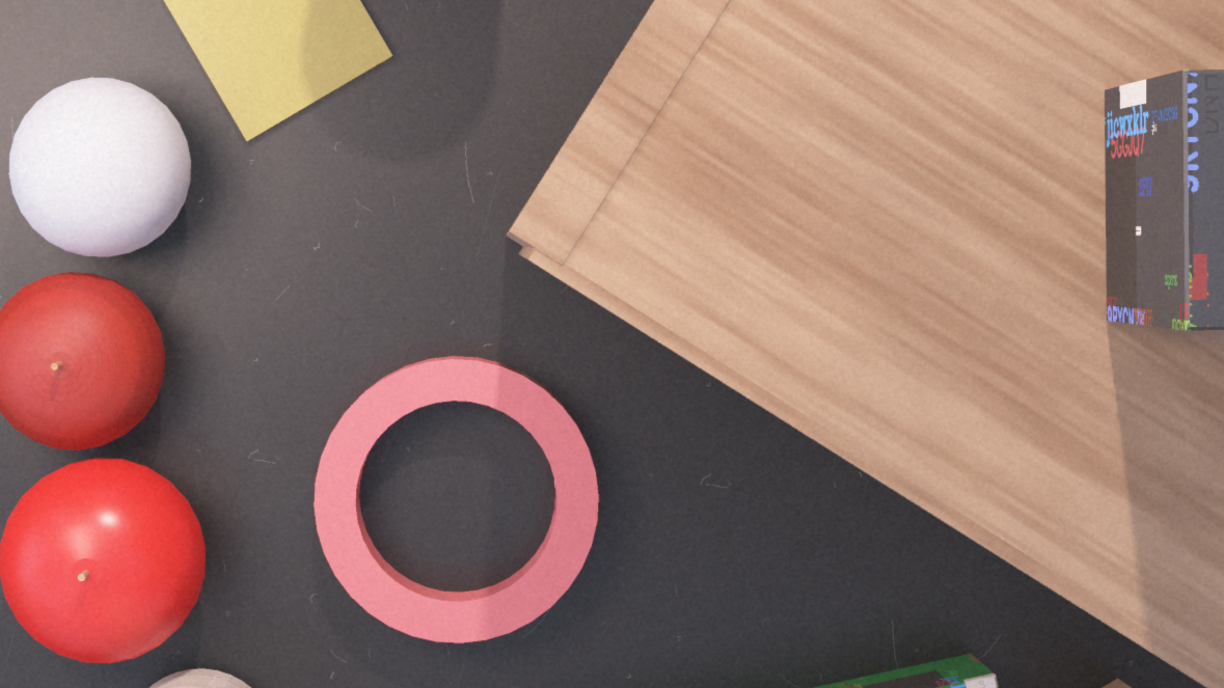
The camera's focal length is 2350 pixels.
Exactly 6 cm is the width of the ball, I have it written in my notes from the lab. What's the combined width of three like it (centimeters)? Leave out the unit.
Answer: 18
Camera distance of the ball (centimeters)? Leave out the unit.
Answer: 77.4
